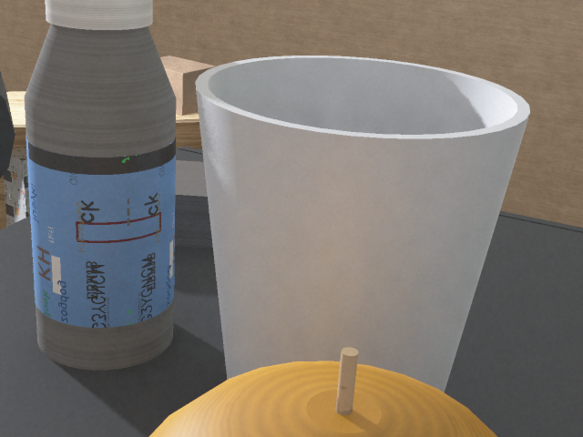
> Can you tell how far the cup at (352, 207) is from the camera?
19 cm.
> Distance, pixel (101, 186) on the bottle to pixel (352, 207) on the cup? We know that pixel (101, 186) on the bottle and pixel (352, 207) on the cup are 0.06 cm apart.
About 9 cm, going by the photo. Is 0.06 cm a typo?
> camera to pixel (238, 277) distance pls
21 cm.
